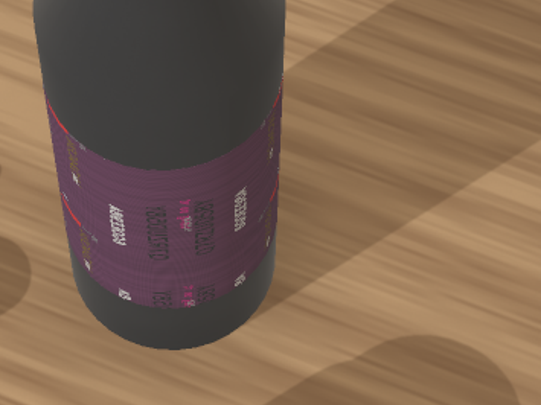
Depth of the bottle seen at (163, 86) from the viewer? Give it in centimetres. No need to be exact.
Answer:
66 centimetres
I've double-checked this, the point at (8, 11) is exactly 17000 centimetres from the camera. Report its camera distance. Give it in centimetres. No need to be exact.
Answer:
It looks closer to 90 centimetres, so I'd double-check that 17000 centimetres.
